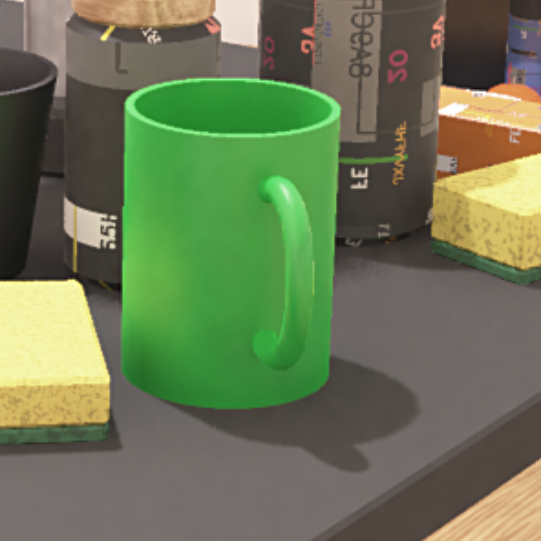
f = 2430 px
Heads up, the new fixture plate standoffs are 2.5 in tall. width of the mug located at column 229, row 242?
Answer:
About 3.1 in
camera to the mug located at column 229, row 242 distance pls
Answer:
About 35.1 in
